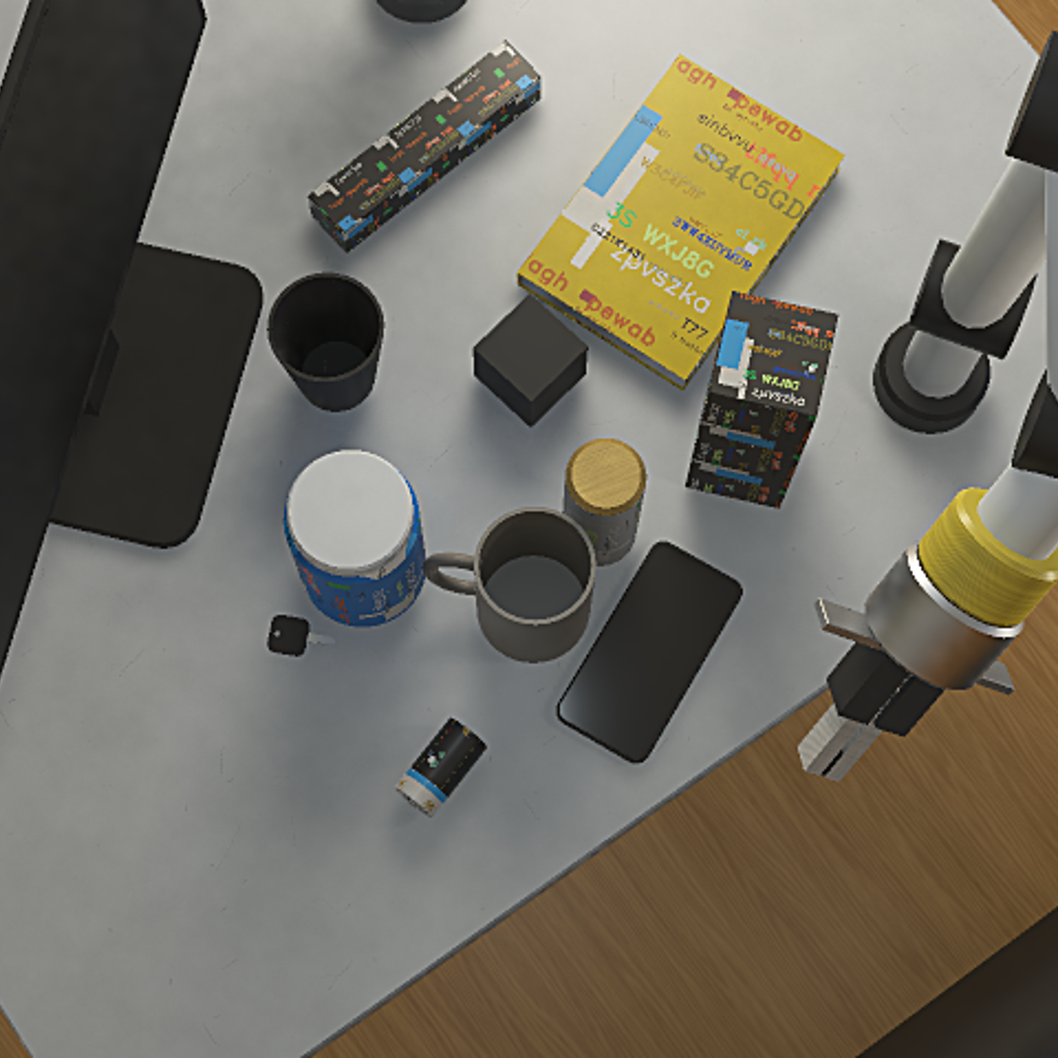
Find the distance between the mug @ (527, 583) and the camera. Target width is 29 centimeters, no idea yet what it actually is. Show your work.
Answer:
True span ≈ 9.2 cm
Edge pixels: (480, 622), (578, 527)
Span in pixels = sqrt((578 - 480)^2 + (622 - 527)^2) = 136 px
Focal length ≈ 2180 px
Depth = focal length * true span / span in pixels = 2180 * 9.2 / 136 = 147.5 cm
